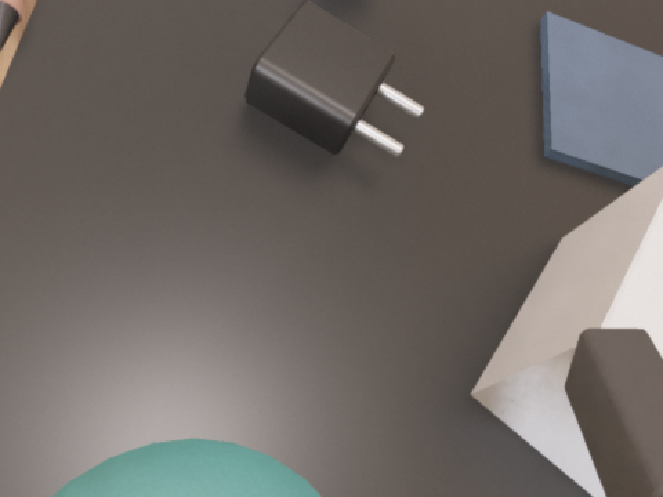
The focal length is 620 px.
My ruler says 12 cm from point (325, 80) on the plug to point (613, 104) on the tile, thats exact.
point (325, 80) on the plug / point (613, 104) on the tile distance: 12 cm
